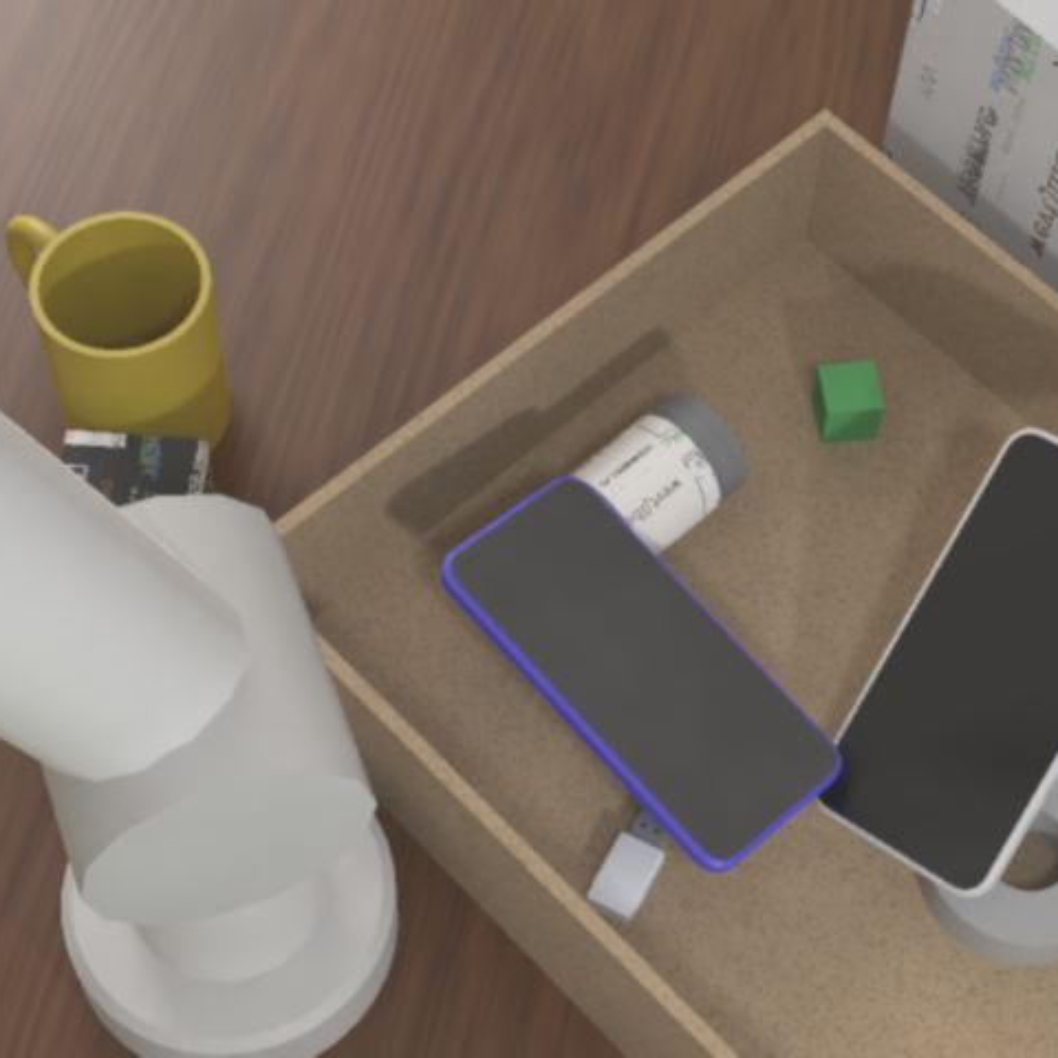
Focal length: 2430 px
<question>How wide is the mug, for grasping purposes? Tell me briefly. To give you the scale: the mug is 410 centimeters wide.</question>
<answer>It looks closer to 6.2 centimeters, so I'd double-check that 410 centimeters.</answer>
